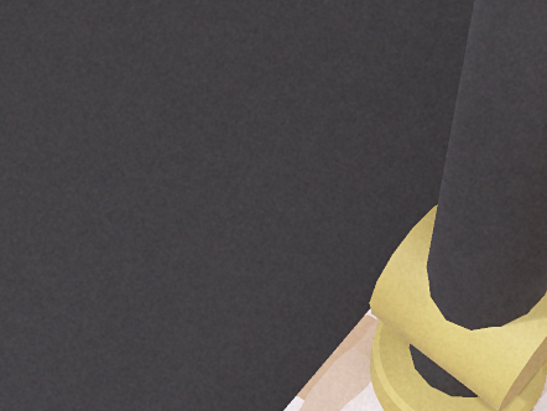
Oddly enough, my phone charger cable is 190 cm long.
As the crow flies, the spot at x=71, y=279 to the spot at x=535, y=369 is 116.3 cm.
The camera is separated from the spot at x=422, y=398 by 57.5 cm.
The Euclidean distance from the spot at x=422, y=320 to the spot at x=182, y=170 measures 124.4 cm.
